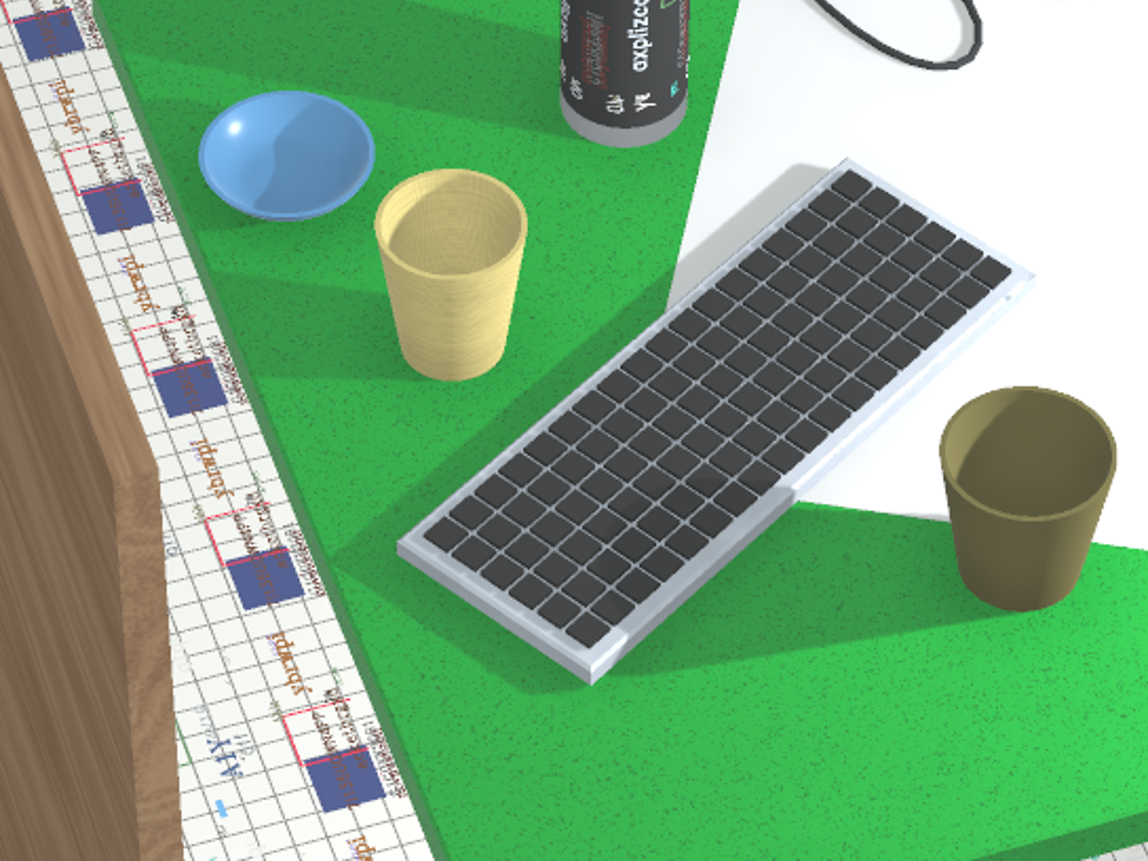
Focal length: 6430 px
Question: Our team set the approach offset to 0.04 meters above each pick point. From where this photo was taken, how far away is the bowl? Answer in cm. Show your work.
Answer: Physical span: about 9.3 cm
Edge pixels: (199, 156), (374, 156)
Span in the image = 374 - 199 = 175 px
Distance from the camera = focal length * physical span / span in the image = 6430 * 9.3 / 175 = 341.7 cm
